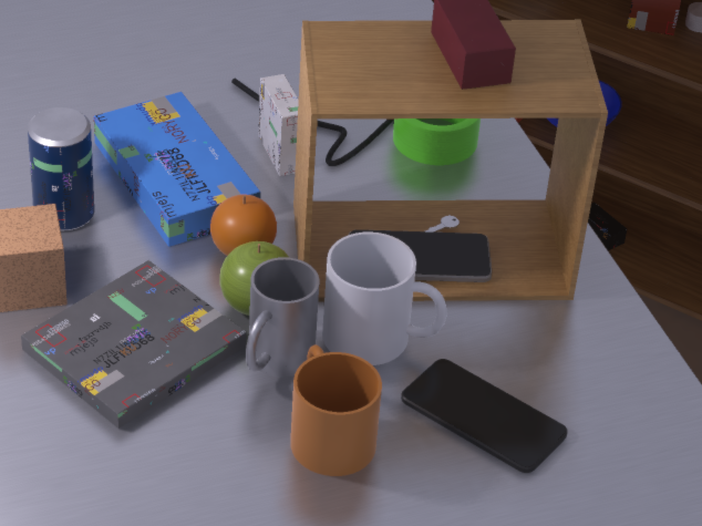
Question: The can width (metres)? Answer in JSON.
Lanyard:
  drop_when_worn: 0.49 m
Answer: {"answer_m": 0.06}

